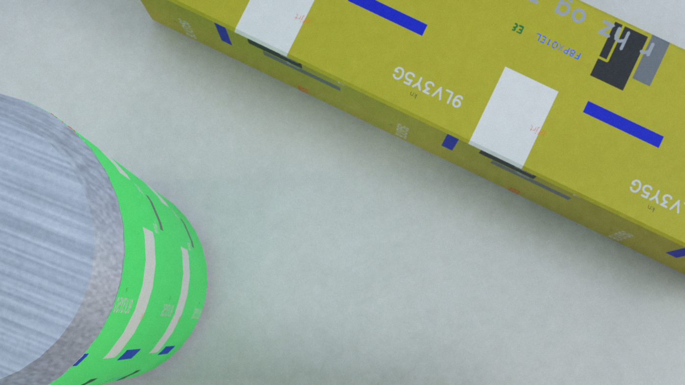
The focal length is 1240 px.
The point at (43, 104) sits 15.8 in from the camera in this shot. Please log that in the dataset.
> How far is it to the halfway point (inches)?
7.9 in
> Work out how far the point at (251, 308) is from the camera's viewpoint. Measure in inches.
Roughly 15.5 in
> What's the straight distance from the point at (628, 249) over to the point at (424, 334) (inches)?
Roughly 2.8 in
